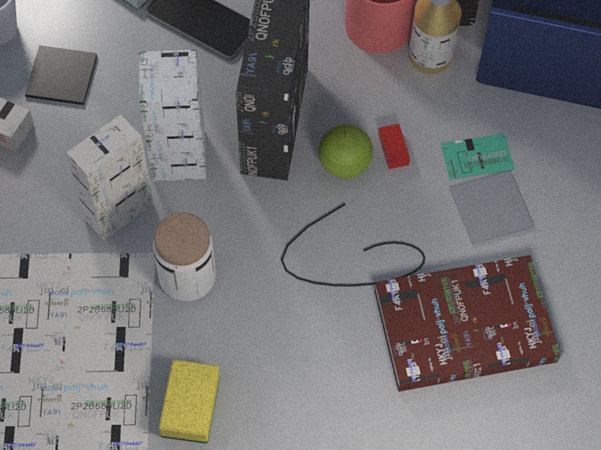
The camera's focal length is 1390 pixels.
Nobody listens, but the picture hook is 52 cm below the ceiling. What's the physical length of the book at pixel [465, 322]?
20 cm
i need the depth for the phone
188 cm
